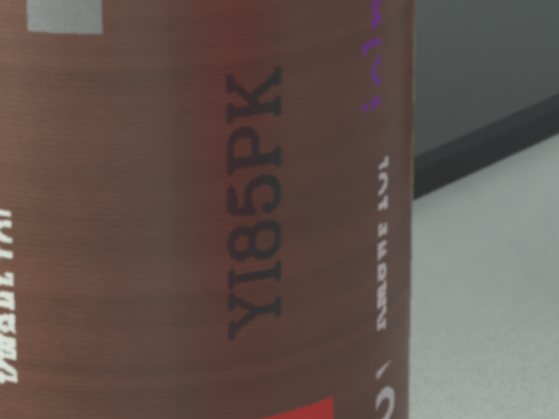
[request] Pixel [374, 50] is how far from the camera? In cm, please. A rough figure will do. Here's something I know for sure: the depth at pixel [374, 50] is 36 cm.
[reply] 36 cm, as you mentioned.
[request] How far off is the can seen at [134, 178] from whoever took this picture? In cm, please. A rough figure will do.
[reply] The camera is 35 cm from the can seen at [134, 178].
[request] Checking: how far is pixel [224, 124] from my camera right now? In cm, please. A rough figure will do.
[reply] That's 35 cm.
